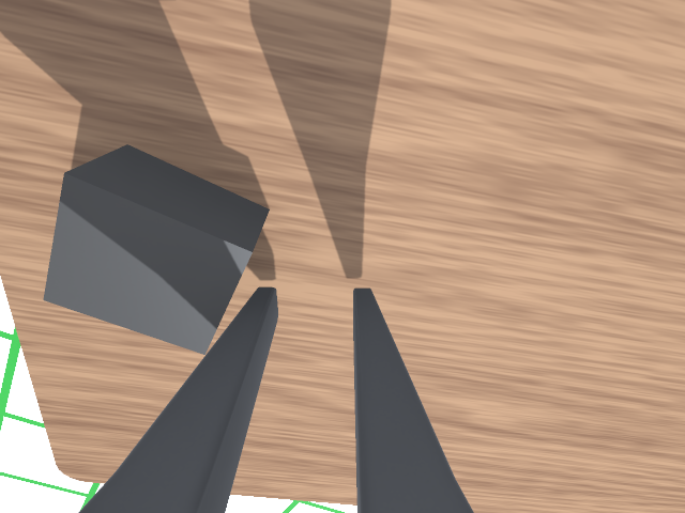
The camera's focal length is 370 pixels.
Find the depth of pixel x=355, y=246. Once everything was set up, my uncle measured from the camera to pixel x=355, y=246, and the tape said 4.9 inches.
4.9 inches.

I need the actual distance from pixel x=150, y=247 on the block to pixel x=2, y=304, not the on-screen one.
Roughly 3.5 inches.

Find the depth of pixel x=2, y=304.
Roughly 5.3 inches.

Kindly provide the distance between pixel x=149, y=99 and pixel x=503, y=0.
Roughly 3.8 inches.

